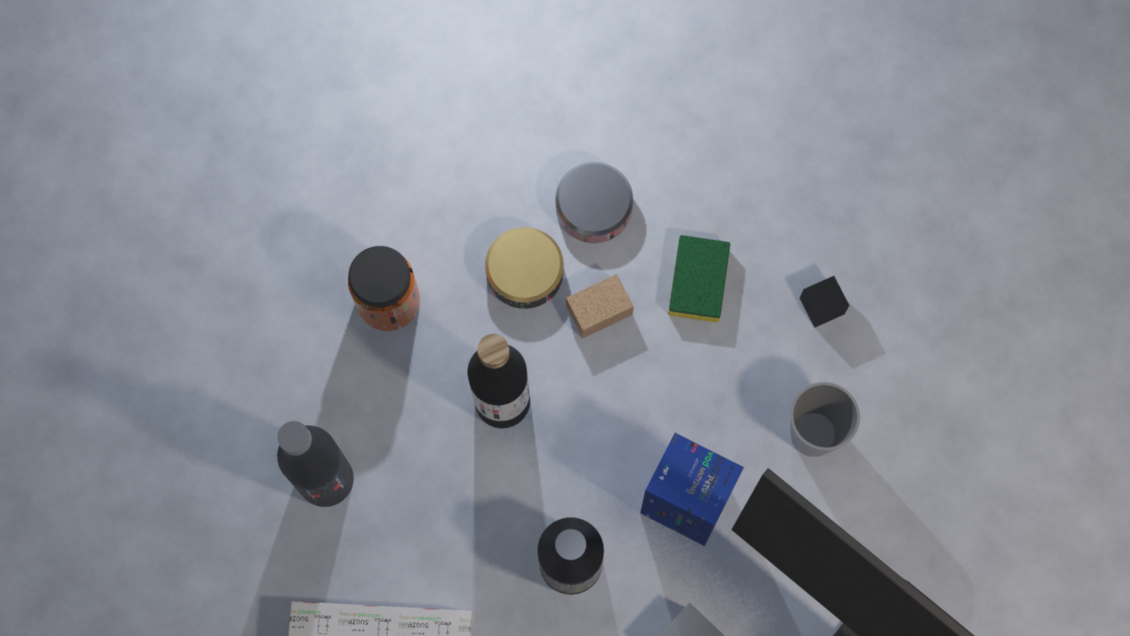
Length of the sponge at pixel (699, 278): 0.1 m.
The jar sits 2.1 m from the camera.
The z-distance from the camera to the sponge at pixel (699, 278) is 2.2 m.
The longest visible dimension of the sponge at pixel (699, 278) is 0.1 m.
